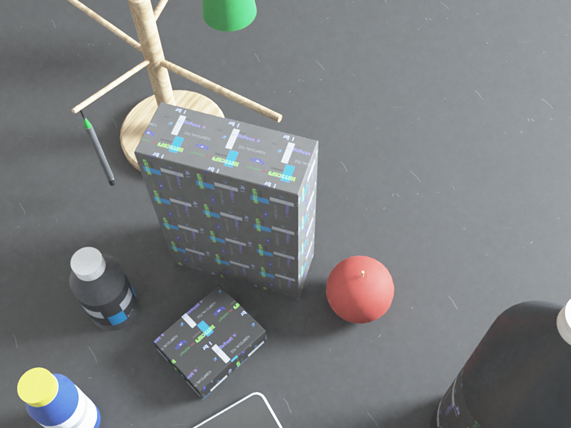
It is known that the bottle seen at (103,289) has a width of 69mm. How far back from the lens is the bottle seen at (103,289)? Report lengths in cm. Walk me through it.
Actual size = 6.9 cm (as stated)
Edges: (79, 300), (126, 275)
Apparent size = sqrt((126 - 79)**2 + (300 - 275)**2) = 53 px
Focal length ~ 680 px
Depth = focal length * actual size / apparent size = 680 * 6.9 / 53 = 88.5 cm
